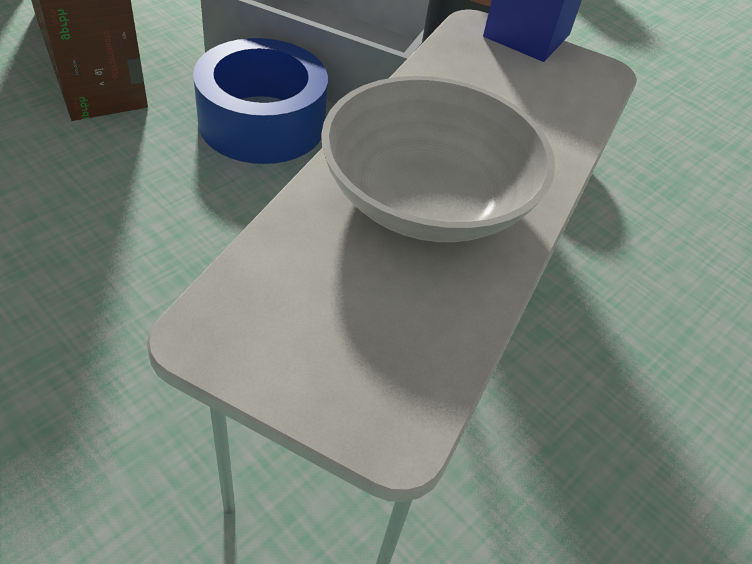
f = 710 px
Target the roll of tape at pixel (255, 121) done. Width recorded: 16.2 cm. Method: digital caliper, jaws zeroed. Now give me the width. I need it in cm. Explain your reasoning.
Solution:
Actual size ≈ 16.2 cm, as given
Answer: 16.2 cm
